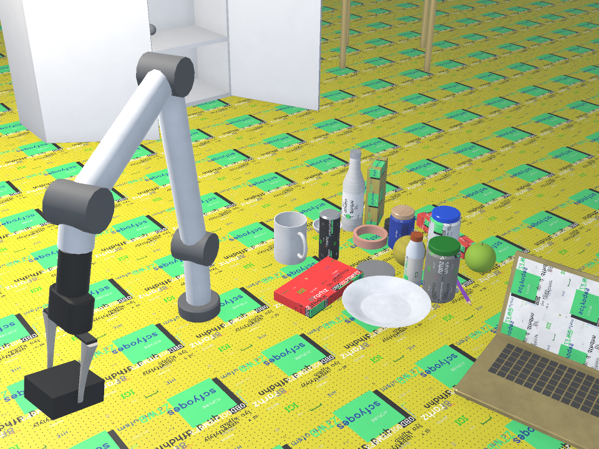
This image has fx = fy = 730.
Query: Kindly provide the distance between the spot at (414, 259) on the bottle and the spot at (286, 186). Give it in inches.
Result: Roughly 25.1 inches.
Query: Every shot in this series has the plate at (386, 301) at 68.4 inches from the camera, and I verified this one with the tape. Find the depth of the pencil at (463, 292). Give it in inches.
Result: Roughly 69.4 inches.
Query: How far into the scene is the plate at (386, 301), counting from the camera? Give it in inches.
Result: 68.4 inches.
